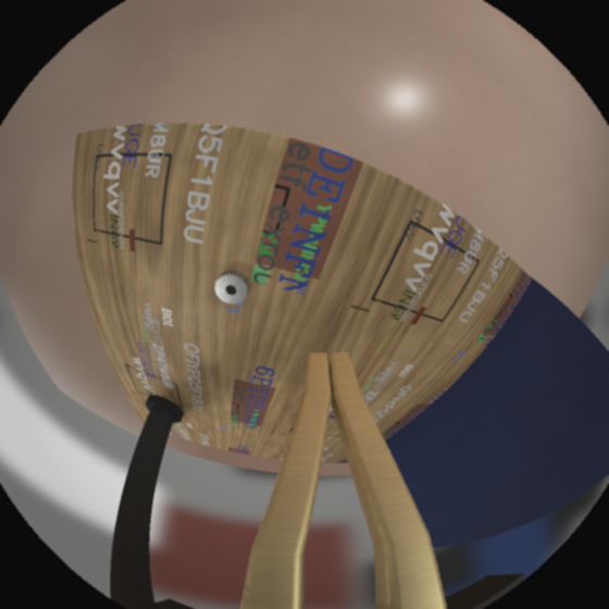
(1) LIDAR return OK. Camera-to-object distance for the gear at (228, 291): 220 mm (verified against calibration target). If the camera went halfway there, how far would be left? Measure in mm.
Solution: 110 mm
